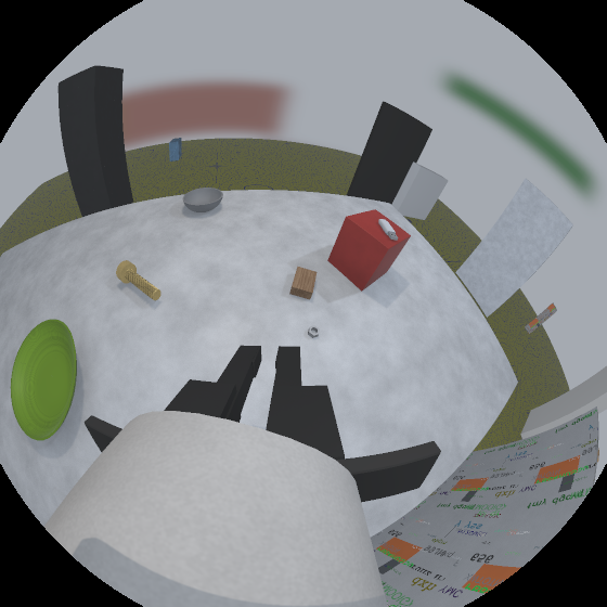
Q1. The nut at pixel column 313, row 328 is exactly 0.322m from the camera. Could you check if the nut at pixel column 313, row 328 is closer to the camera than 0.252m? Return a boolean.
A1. false

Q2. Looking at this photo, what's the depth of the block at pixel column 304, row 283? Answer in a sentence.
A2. Relative to the camera, the block at pixel column 304, row 283 sits at a depth of 0.353m.

